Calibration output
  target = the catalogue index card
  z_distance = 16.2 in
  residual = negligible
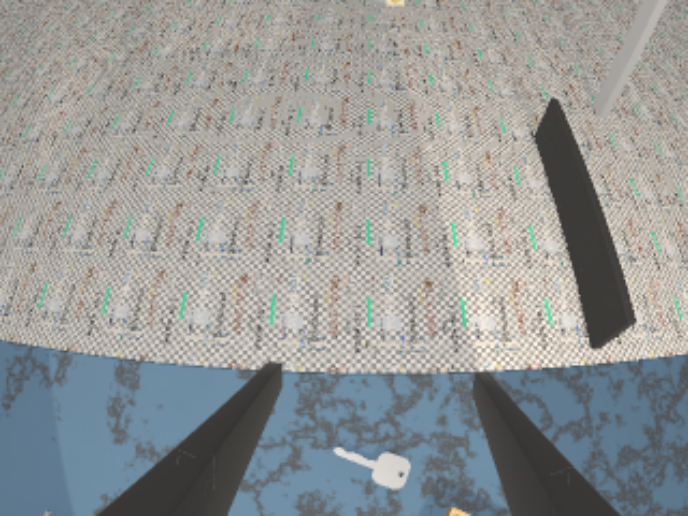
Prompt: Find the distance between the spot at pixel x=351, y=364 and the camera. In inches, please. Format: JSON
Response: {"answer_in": 44.5}

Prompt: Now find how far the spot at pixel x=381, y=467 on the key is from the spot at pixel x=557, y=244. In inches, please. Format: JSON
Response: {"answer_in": 49.8}

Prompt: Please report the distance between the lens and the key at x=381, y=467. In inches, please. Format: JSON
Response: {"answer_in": 11}

